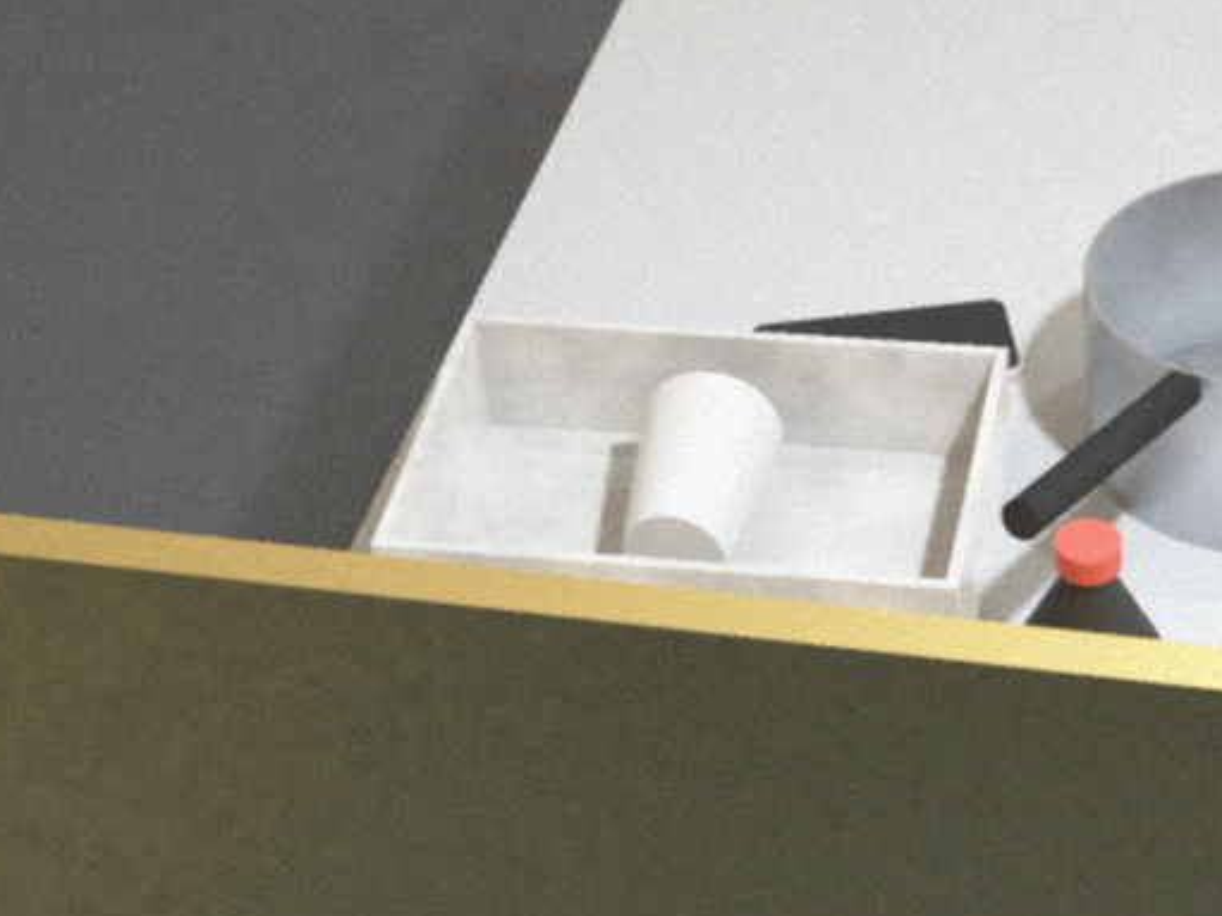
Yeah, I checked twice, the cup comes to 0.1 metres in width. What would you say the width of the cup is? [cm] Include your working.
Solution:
True size = 10.0 cm, as given
Answer: 10.0 cm
